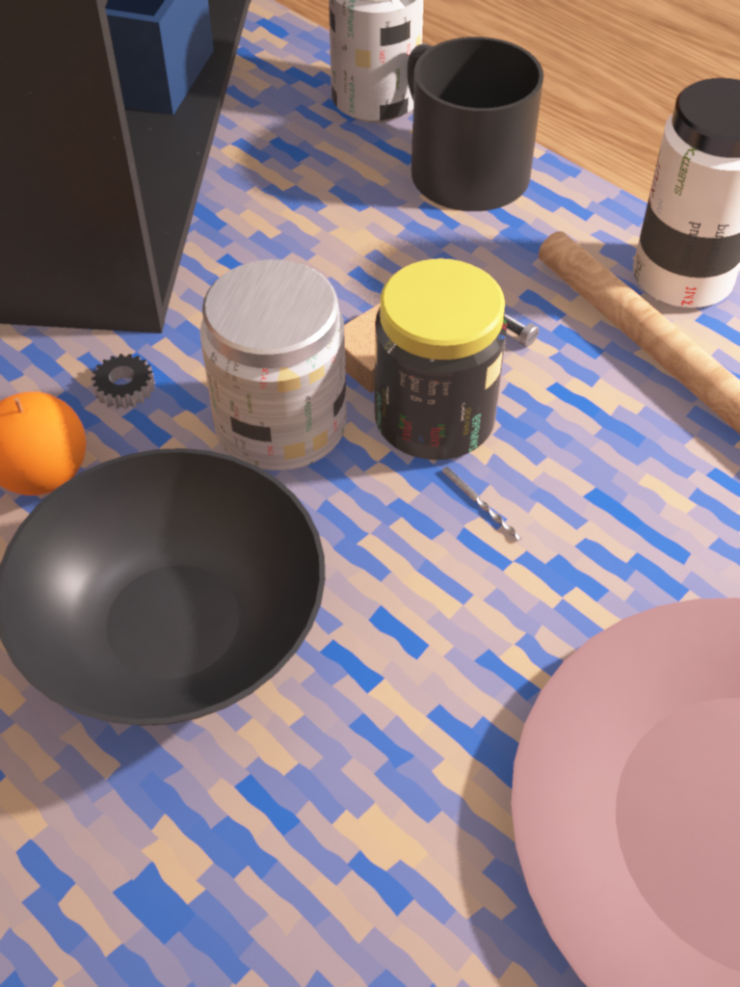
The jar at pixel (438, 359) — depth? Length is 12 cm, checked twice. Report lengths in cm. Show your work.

True span ≈ 12.0 cm (as stated)
Edges: (440, 259), (440, 459)
Apparent span = 459 − 259 = 200 px
Focal length ≈ 1180 px
Depth = focal length × true span ÷ apparent span = 1180 × 12.0 ÷ 200 = 70.8 cm
